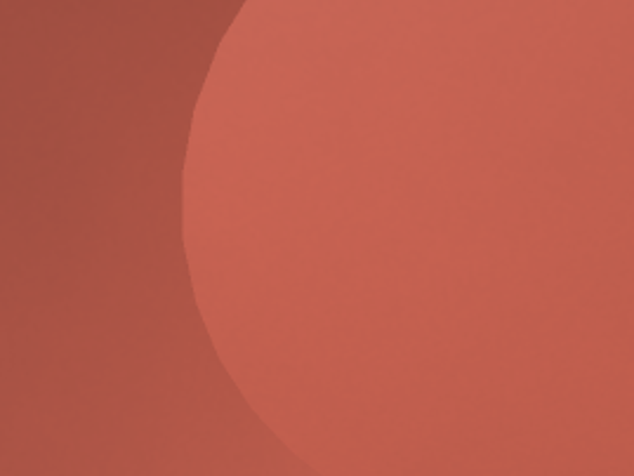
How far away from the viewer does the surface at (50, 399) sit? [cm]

12.1 centimeters

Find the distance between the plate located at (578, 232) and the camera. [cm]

12 centimeters

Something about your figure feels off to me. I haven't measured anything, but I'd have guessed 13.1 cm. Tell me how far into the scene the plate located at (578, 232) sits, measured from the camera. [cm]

12 centimeters

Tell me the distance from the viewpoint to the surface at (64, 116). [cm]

11.2 centimeters

